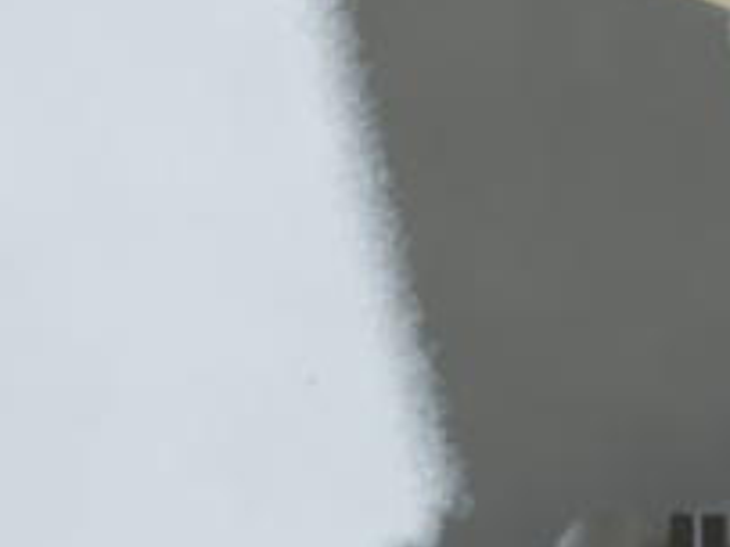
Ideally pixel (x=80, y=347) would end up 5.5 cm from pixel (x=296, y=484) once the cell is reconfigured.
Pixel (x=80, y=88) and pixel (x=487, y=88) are 6.7 cm apart.
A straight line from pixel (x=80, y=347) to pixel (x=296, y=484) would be 4.3 cm long.
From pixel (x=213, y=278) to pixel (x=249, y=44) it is 3.9 cm.
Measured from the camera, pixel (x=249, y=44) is 22.1 cm away.
